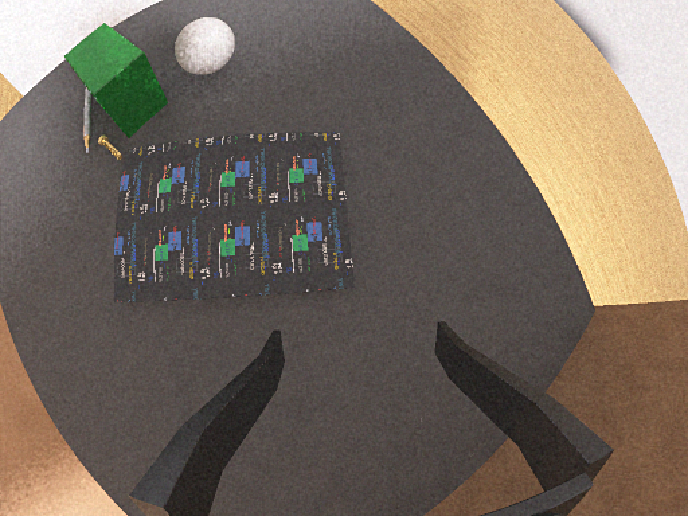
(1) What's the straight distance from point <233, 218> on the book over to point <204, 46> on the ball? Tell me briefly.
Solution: Somewhere around 17.7cm.
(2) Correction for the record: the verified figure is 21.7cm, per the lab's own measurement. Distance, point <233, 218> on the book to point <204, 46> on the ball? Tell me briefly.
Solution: It comes to 21.7cm.
